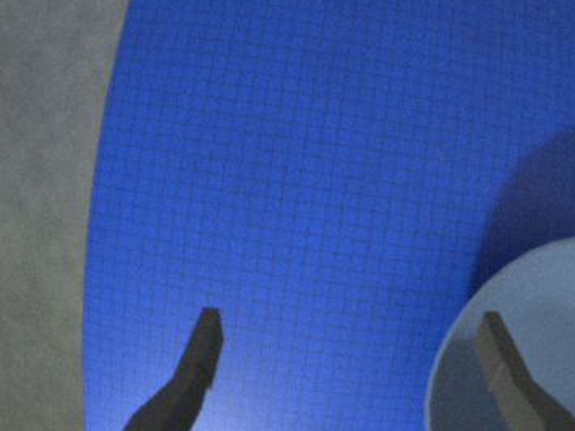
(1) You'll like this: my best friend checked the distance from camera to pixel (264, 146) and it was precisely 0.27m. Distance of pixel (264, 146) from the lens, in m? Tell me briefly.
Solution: 0.27m, going by the figure you gave.
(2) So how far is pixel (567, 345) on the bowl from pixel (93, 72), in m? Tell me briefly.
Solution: I get 1.257m.
